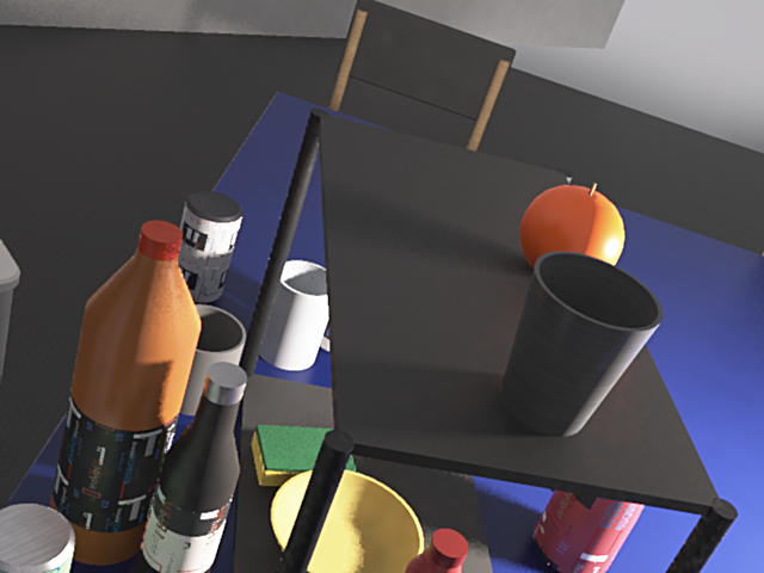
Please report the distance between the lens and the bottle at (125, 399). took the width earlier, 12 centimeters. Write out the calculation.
Actual size = 12.0 cm (from the question)
Endpoints: (73, 379), (181, 406)
Size in the image = √((181 − 73)² + (406 − 379)²) = 111 px
Focal length ≈ 1040 px
Distance = focal length × actual size / size in the image = 1040 × 12.0 / 111 = 112.4 cm
